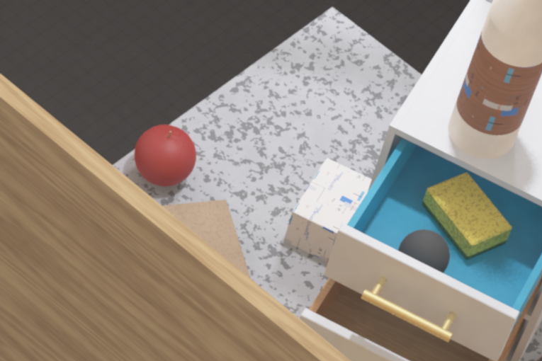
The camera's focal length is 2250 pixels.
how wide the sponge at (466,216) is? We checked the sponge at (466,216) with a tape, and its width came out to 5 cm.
5 cm
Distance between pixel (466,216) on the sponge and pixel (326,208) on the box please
roughly 19 cm
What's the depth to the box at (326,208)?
roughly 207 cm
